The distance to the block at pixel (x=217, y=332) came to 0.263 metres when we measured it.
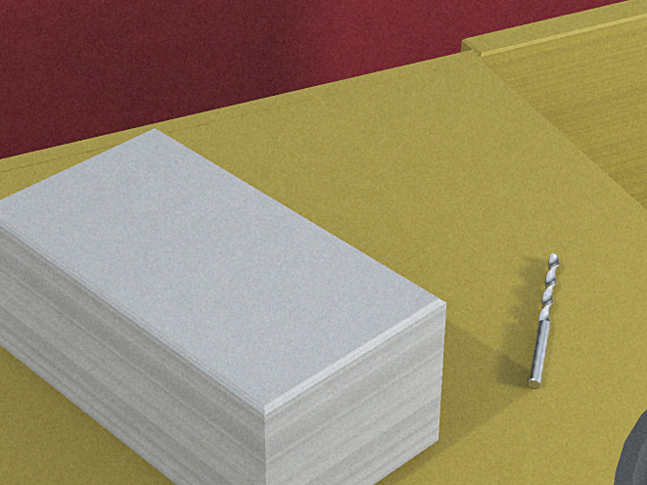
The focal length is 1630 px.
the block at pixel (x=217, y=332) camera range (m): 0.263
